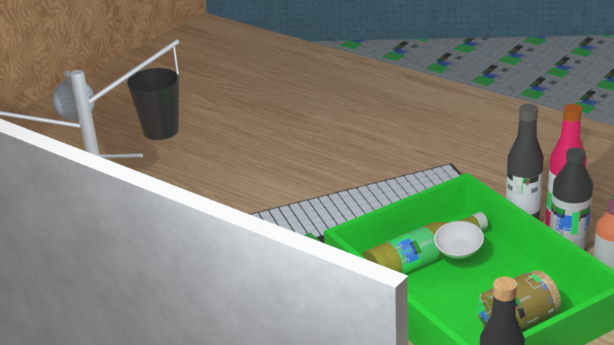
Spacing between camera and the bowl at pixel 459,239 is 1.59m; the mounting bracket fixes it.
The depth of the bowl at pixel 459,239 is 1.59m.
